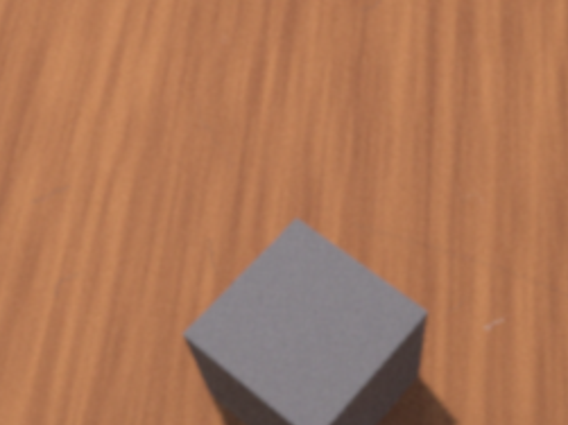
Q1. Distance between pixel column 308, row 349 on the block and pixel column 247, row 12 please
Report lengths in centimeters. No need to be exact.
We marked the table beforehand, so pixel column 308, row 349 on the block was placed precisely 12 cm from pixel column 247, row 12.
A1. You said it's 12 cm.

